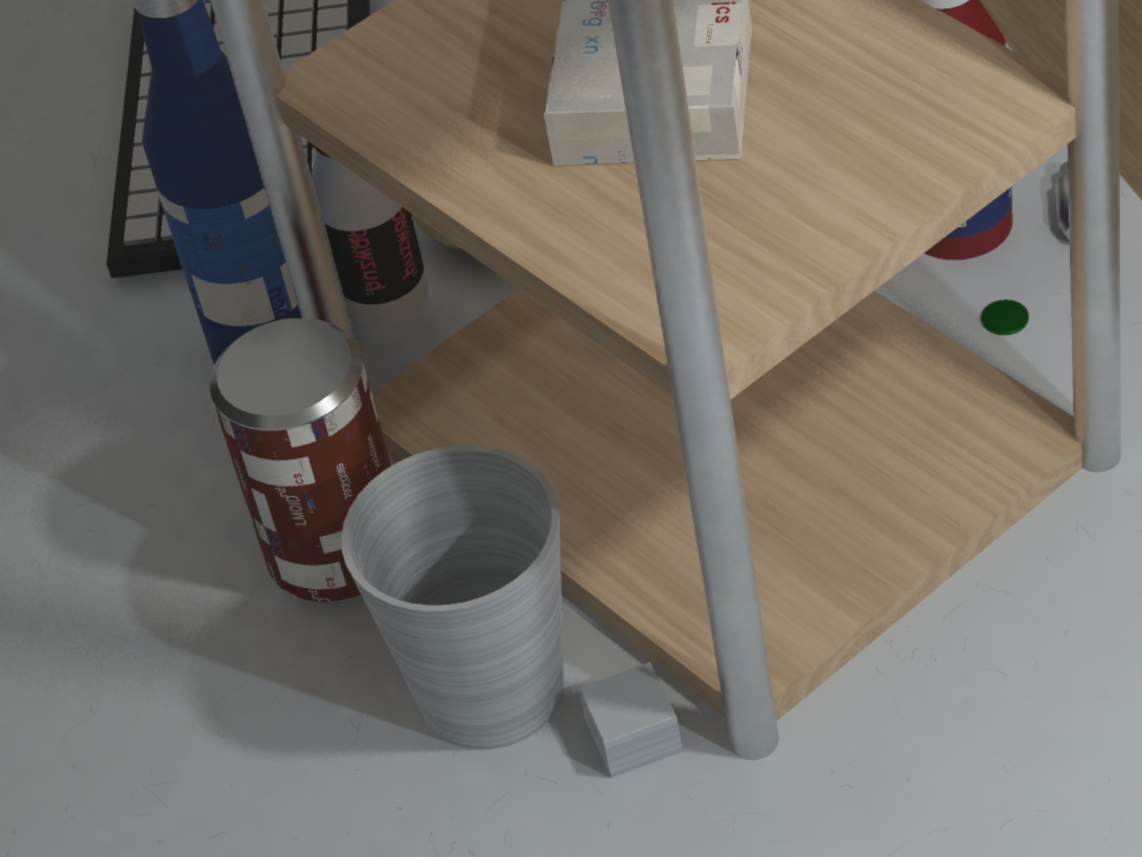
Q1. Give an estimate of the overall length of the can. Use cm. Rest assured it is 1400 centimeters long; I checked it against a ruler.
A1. That 1400 centimeters doesn't fit this picture. I'd estimate 13.2 centimeters.

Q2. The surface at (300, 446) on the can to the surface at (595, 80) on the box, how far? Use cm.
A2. 20.5 centimeters.

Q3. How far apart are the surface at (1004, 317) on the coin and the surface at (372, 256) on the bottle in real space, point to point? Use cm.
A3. 30 centimeters.

